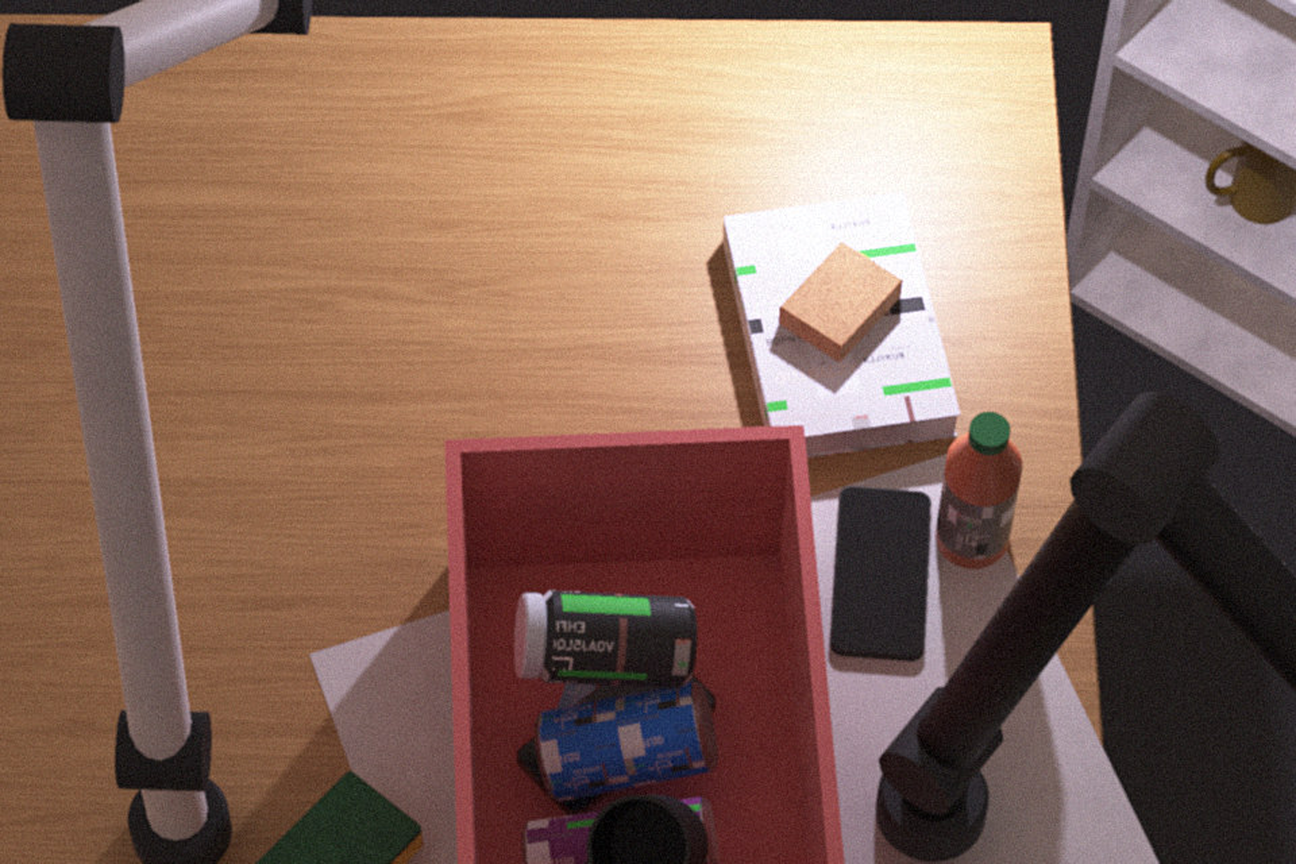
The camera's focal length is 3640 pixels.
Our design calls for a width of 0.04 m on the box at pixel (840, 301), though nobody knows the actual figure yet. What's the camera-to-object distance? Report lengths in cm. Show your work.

Real span ≈ 8.5 cm
Opposite edges: (805, 339), (875, 263)
Apparent span = √((875 − 805)² + (339 − 263)²) = 103 px
Distance = focal length × real span ÷ apparent span = 3640 × 8.5 ÷ 103 = 300.4 cm
